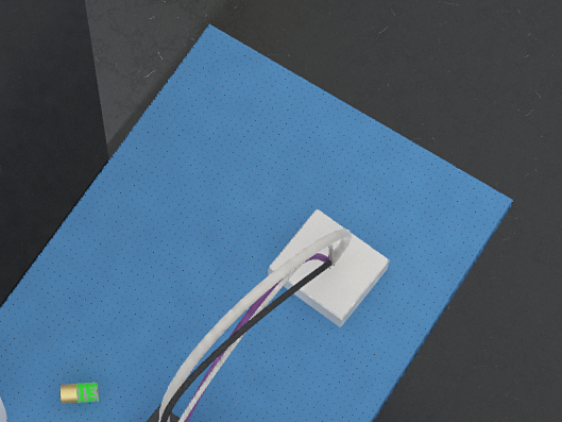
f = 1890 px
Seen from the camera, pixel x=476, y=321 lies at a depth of 11.4 ft.
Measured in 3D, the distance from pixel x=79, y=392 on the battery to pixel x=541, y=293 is 4 ft.
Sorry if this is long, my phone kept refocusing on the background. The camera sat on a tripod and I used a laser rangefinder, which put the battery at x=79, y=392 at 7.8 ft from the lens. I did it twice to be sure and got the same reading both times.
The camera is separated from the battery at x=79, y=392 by 7.8 ft.
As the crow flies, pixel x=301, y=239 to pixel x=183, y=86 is 0.9 ft.
